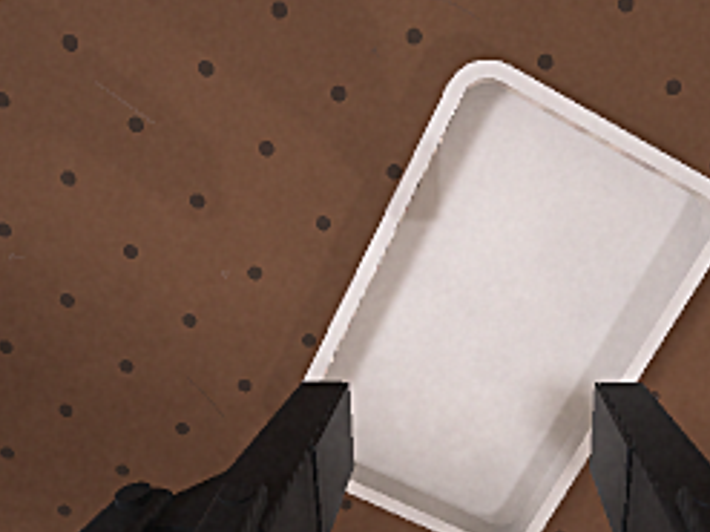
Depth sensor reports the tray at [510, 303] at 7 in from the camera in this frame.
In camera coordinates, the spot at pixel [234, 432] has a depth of 8 in.
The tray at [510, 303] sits 7 in from the camera.
